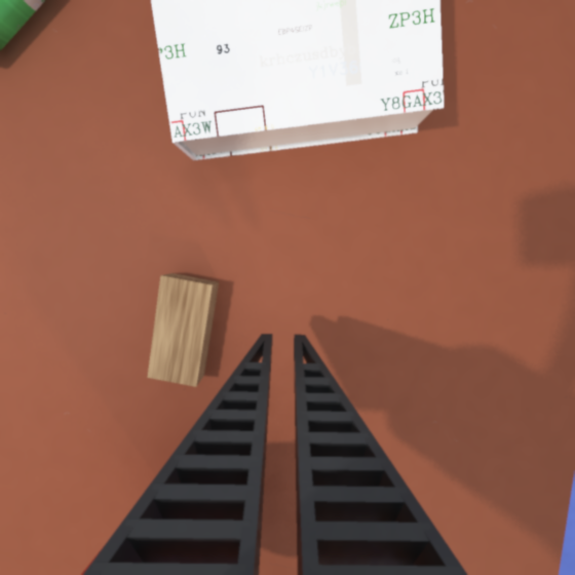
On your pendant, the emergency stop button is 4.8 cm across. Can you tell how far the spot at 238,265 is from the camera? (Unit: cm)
Around 17 cm

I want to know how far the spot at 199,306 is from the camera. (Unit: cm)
Around 15.9 cm

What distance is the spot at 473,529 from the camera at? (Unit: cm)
Around 18.8 cm

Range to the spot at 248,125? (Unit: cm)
Around 13.2 cm

